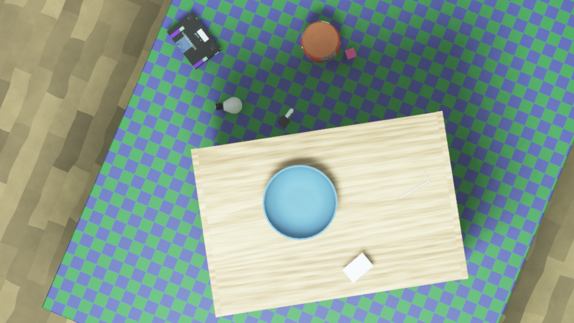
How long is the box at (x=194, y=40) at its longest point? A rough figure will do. 9 centimeters
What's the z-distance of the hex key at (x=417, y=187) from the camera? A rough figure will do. 332 centimeters
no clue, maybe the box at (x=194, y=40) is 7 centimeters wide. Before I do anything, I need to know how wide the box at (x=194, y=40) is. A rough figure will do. 6 centimeters
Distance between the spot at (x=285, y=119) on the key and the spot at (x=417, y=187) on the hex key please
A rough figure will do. 63 centimeters
